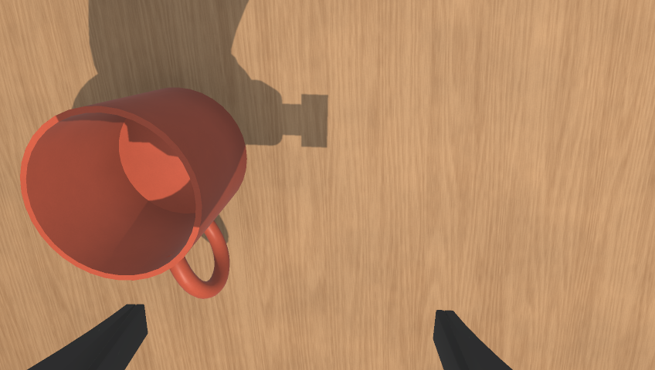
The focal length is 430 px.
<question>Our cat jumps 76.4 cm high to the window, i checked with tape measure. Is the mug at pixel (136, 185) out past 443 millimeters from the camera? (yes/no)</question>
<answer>No</answer>
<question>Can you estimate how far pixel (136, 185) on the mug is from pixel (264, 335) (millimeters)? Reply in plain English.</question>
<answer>A string stretched from pixel (136, 185) on the mug to pixel (264, 335) would measure 149 millimeters.</answer>
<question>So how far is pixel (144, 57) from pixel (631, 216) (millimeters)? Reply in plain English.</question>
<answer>In the real scene, pixel (144, 57) and pixel (631, 216) are separated by 337 millimeters, point to point.</answer>
